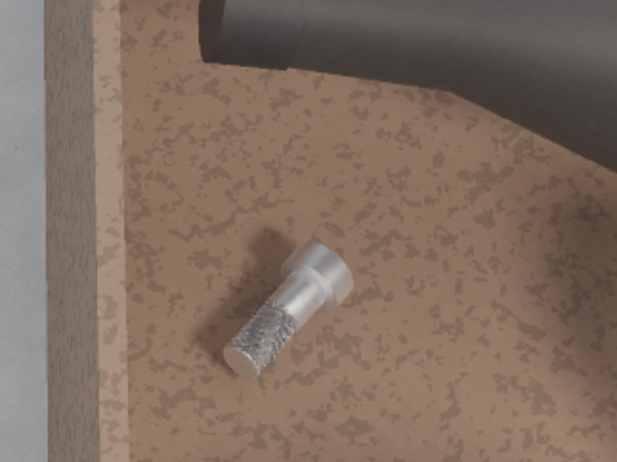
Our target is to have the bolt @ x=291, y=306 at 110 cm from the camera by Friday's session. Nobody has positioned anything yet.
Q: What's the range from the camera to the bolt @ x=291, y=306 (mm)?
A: 918 mm from the camera.
